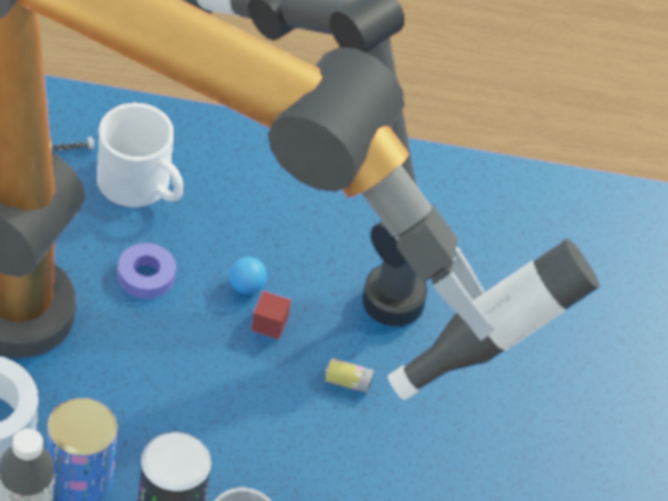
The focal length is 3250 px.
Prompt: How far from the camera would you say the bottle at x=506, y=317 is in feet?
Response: 10.7 ft.

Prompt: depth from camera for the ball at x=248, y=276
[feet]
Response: 12.2 ft.

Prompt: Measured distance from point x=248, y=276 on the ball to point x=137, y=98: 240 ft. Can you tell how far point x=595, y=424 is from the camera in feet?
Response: 12.1 ft.

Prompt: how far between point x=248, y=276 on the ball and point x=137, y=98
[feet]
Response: I think there's been a mix-up: it looks like 1.1 ft, not 240 ft.

